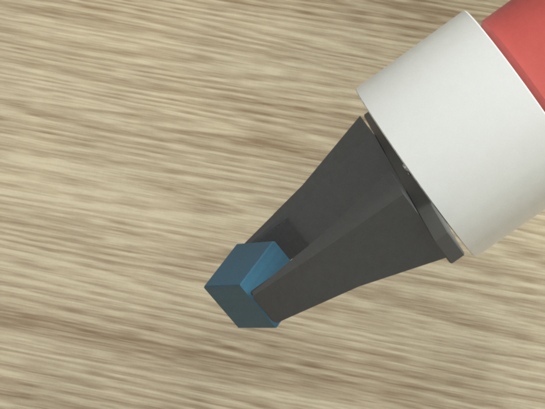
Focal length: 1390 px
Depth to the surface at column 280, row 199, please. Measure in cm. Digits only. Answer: 78.1
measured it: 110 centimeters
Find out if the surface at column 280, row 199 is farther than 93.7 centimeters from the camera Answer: yes
